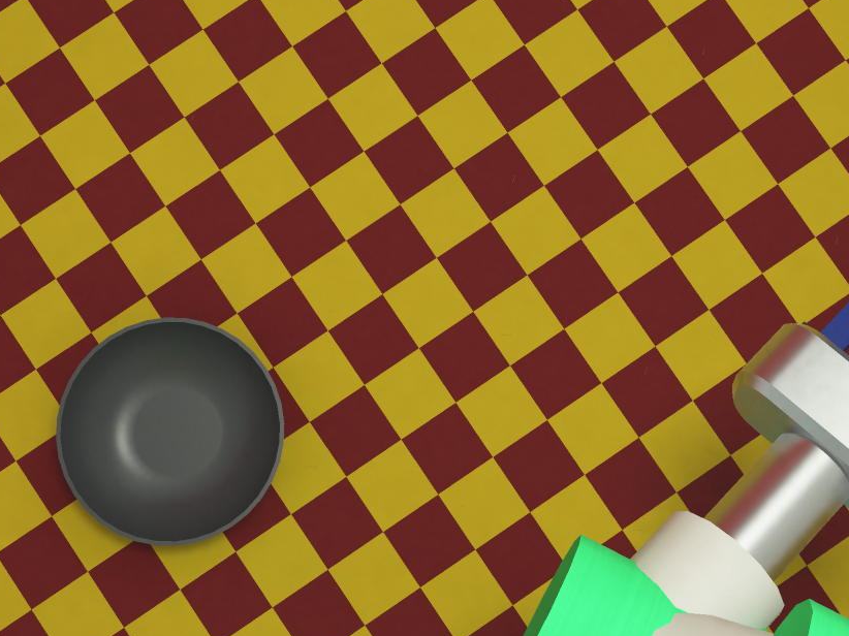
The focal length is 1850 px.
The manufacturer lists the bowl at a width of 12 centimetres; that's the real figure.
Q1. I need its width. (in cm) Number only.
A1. 12

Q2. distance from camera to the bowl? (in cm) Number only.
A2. 101

